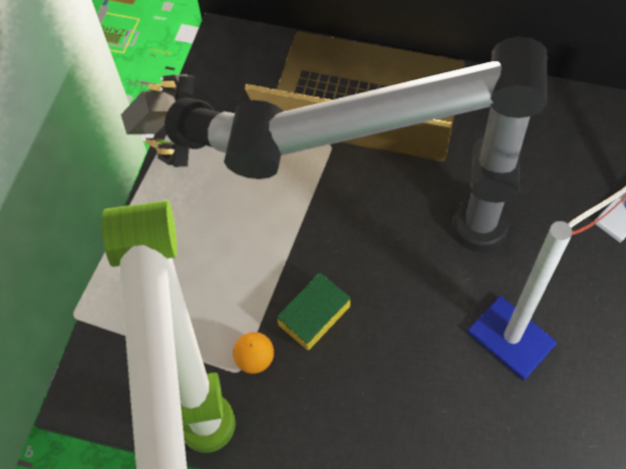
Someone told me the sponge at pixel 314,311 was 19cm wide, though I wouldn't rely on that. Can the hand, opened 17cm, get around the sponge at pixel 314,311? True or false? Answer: true
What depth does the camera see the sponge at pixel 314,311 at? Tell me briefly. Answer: I'd estimate 140cm.
